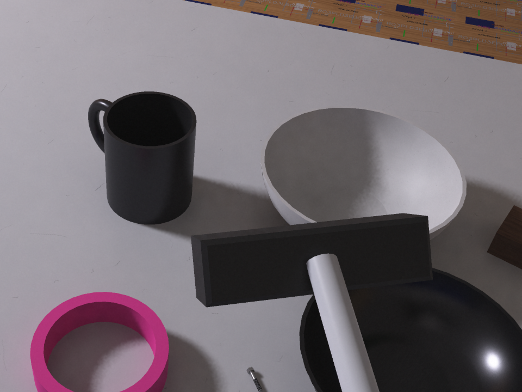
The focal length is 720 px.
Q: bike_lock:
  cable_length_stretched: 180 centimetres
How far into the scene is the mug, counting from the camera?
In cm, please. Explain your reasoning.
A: Real size ≈ 7.3 cm
Opposite edges: (106, 165), (194, 150)
Apparent size = √((194 − 106)² + (165 − 150)²) = 89 px
Depth = focal length × real size / apparent size = 720 × 7.3 / 89 = 59.1 cm
